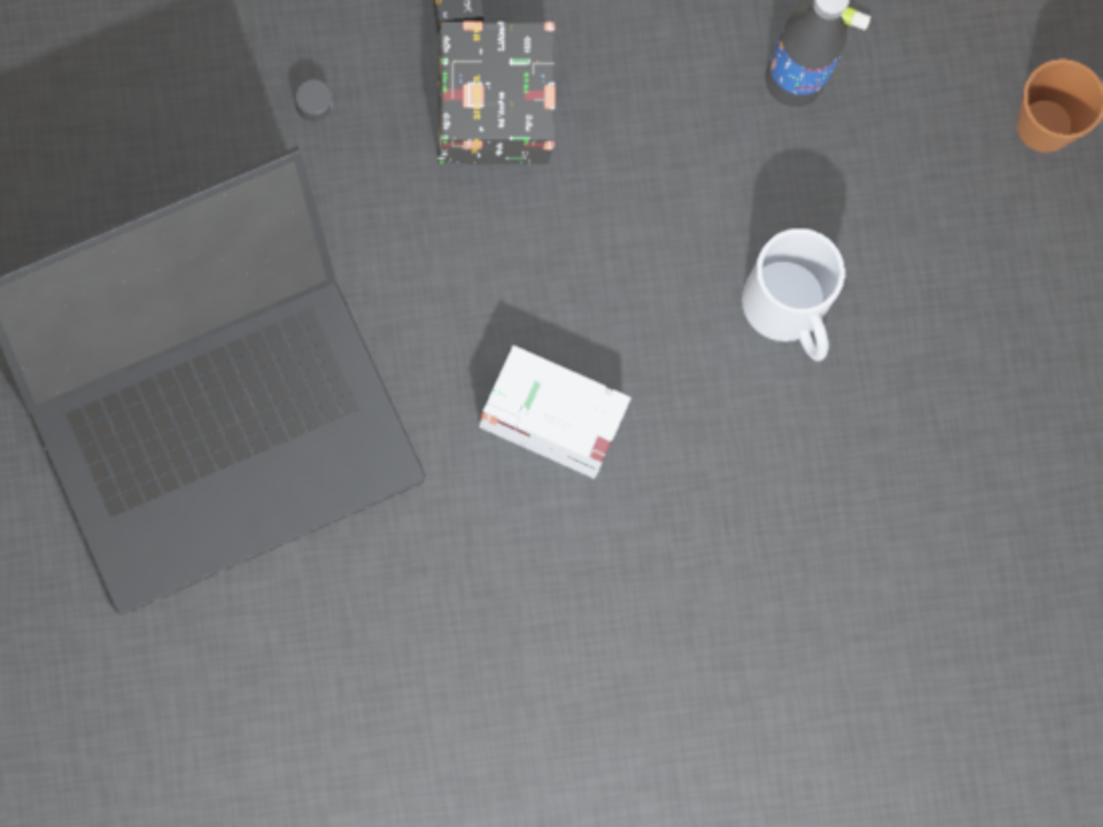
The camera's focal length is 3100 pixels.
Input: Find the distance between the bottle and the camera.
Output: 2.96 m
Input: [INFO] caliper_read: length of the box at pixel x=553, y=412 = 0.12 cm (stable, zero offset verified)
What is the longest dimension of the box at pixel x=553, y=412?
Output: Roughly 0.12 m. The 0.12 cm figure must have the wrong number or unit.
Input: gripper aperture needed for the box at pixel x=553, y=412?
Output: 0.08 m
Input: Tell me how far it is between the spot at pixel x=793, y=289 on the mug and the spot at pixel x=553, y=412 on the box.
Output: 0.29 m
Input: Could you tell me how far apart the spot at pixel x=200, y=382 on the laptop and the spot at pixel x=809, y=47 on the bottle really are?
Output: 0.67 m
